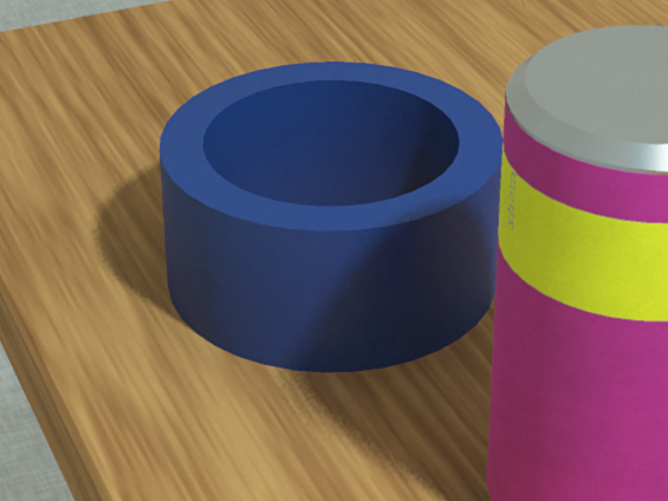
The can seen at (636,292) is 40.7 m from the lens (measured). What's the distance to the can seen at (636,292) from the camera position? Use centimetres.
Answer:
Roughly 40.7 cm. The 40.7 m figure must have the wrong number or unit.
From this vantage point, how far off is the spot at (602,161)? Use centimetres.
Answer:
approximately 39.3 cm
